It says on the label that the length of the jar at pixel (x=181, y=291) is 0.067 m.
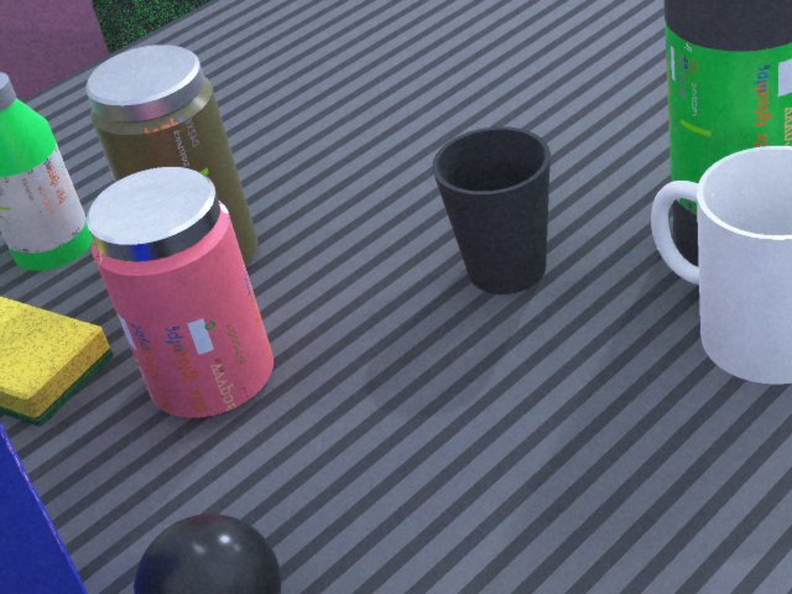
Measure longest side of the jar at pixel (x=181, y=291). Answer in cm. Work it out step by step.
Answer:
Physical size ≈ 6.7 cm (from the question)
So the length is 6.7 cm.
